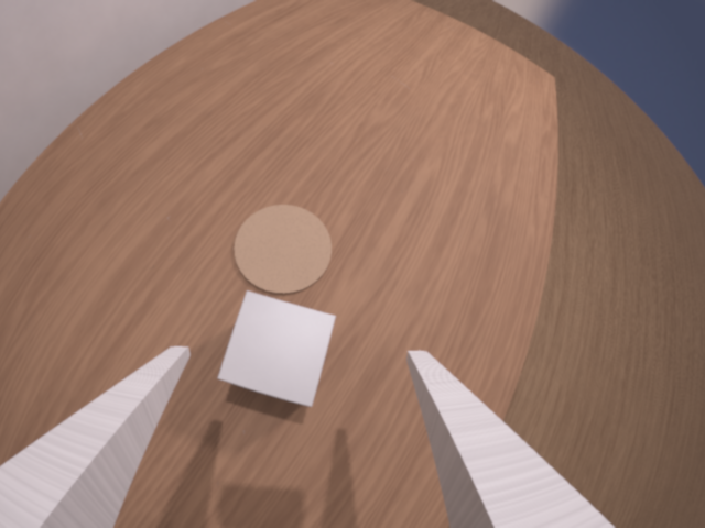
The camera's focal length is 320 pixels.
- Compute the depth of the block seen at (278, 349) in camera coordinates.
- Its depth is about 18.8 cm.
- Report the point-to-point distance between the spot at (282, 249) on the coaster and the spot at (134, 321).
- Roughly 14.8 cm.
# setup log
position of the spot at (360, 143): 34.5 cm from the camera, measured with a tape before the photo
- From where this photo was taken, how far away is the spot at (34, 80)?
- The depth is 23.4 cm.
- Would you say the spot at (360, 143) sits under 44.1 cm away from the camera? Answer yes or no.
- Yes.
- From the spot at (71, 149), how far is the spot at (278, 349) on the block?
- I get 38.1 cm.
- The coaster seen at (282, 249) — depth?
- The camera is 27.4 cm from the coaster seen at (282, 249).
